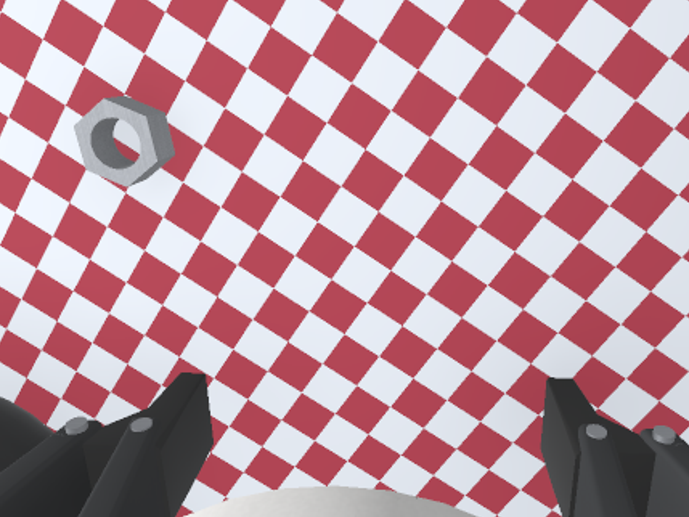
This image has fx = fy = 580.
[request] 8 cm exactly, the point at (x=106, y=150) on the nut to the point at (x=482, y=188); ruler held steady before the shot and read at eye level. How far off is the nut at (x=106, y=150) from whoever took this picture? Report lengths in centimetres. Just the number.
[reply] 12.7
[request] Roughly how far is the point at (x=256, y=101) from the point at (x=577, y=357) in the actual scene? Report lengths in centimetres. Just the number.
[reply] 9.1
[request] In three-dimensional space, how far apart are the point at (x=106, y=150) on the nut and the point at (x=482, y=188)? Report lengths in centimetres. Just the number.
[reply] 8
